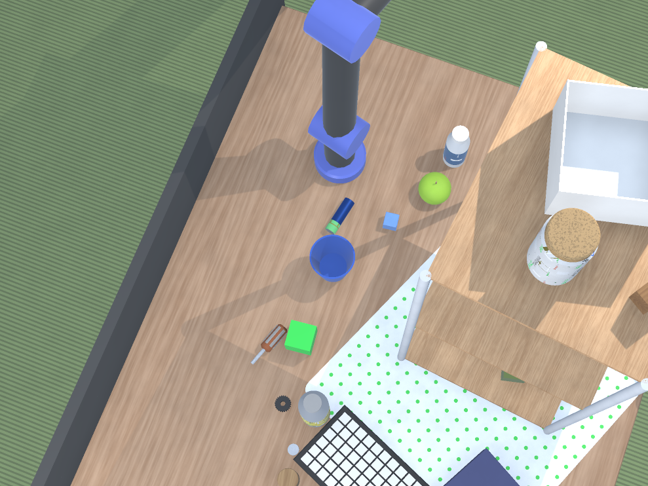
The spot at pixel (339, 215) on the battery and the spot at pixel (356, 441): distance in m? Just about 0.41 metres.
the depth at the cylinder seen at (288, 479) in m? Approximately 1.73 metres.
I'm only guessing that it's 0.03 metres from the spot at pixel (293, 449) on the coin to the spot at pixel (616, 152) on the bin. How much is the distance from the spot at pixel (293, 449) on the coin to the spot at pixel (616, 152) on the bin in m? Close to 0.82 metres.
